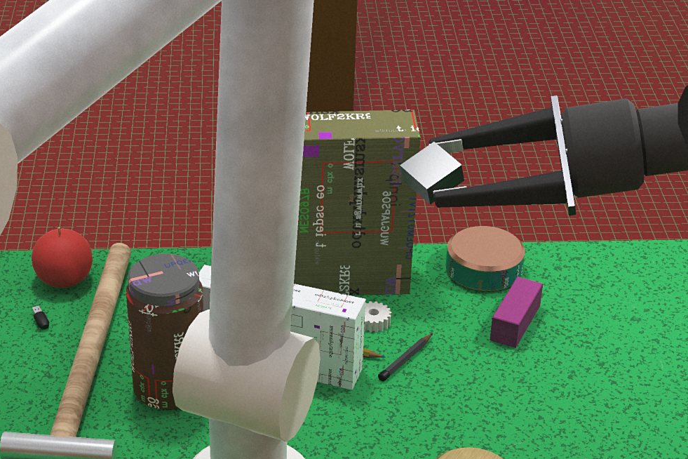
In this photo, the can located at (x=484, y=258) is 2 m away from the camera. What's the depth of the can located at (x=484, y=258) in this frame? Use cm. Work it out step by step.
Depth = 200.0 cm (given)
No estimate is needed, so the answer is 200.0 cm.
